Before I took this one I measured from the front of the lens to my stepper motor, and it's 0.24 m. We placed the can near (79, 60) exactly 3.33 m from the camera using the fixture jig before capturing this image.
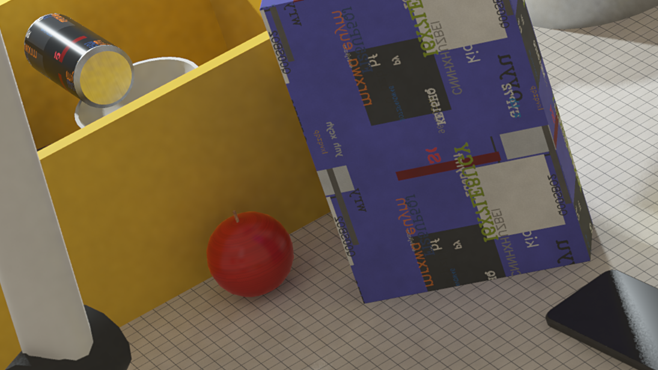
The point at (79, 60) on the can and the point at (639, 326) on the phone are 0.7 m apart.
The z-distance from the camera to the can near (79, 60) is 3.33 m.
